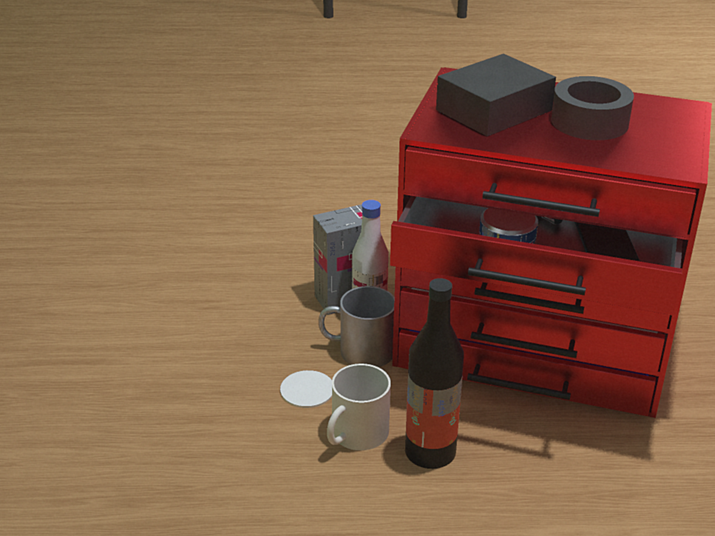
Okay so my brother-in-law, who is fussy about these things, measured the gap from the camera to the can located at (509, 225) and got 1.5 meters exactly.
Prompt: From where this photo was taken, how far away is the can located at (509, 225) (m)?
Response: 1.5

